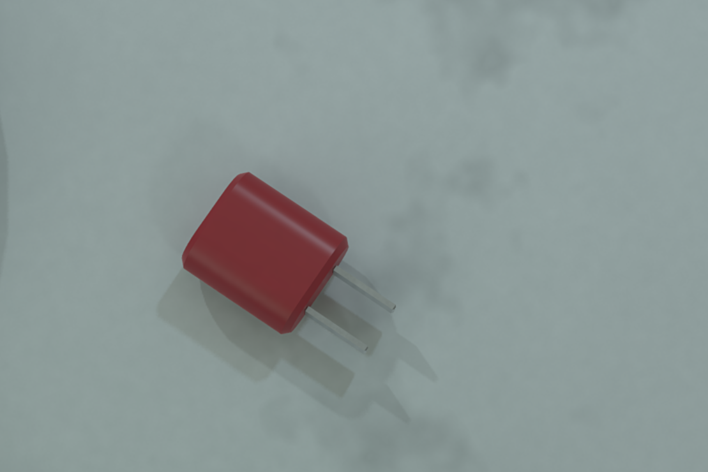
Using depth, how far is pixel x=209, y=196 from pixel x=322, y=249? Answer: 39 millimetres
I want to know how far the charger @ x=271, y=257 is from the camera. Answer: 511 millimetres
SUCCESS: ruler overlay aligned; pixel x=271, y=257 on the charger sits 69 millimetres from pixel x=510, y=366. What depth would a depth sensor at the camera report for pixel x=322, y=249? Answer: 510 millimetres
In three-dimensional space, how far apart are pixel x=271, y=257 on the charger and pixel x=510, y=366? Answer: 69 millimetres
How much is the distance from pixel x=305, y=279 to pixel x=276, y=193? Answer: 24 millimetres
